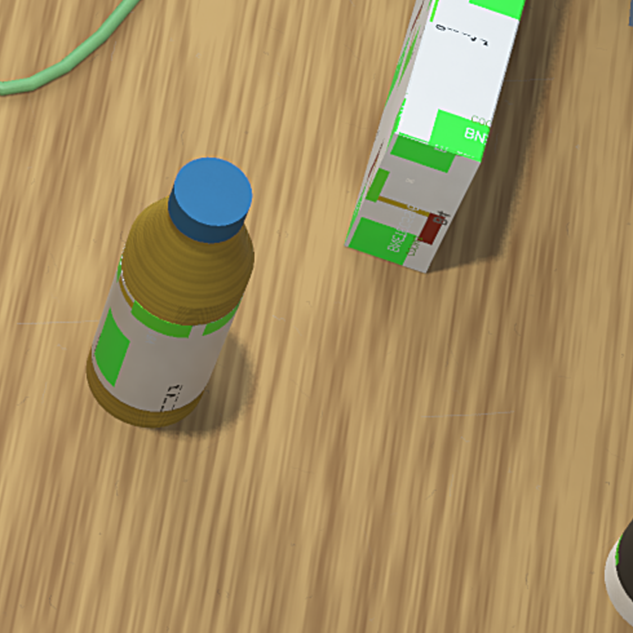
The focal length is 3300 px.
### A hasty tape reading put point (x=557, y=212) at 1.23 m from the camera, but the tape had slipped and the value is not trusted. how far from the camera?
Roughly 1.45 m

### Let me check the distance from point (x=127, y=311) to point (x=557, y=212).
Roughly 0.24 m

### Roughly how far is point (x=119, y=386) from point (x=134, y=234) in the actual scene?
Roughly 0.09 m

